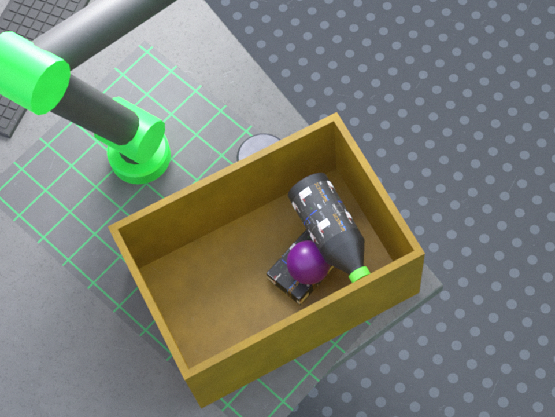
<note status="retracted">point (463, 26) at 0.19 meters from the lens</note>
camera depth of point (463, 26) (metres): 2.87
